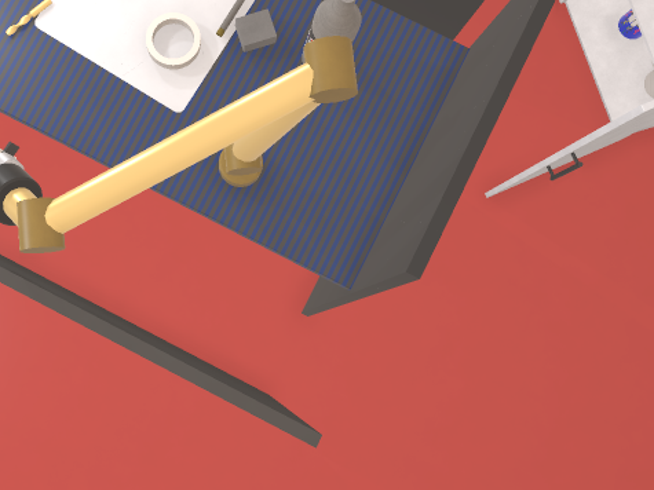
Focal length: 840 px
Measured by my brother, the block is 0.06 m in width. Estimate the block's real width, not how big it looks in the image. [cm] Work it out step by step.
Actual size = 6.0 cm (given)
There's nothing to calculate: the width is 6.0 cm.
